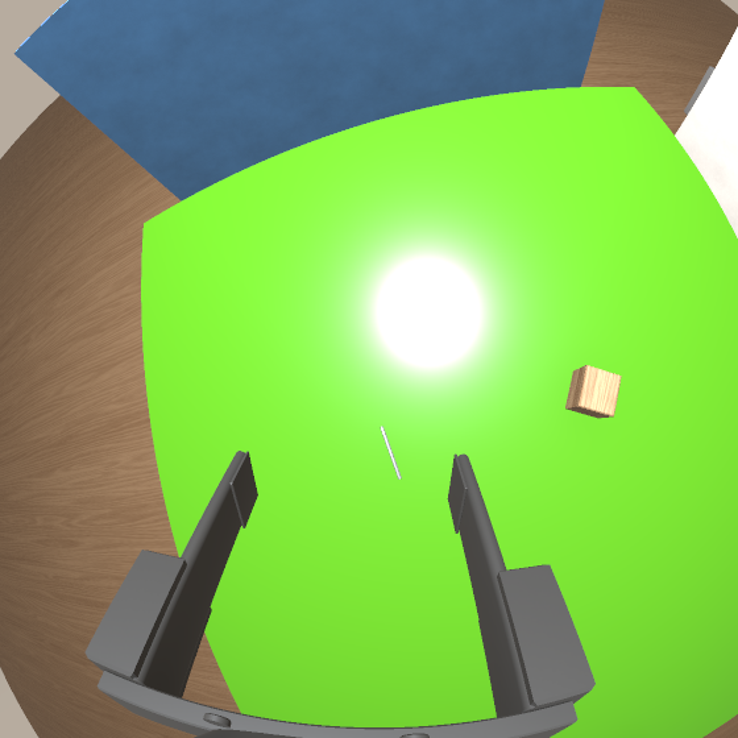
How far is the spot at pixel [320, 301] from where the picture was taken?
354 mm.
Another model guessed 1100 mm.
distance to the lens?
354 mm.
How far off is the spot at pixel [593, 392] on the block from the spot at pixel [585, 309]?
91 mm.
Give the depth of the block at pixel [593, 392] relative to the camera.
259 mm.
